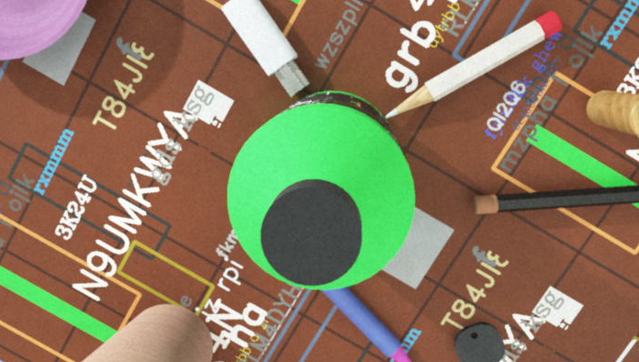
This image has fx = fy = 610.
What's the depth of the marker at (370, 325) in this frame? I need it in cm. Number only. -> 33.4
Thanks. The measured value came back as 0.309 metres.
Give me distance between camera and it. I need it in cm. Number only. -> 30.9
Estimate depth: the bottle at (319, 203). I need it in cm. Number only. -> 16.2
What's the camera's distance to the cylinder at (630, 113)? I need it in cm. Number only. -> 24.4
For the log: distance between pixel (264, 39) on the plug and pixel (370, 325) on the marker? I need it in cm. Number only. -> 15.1
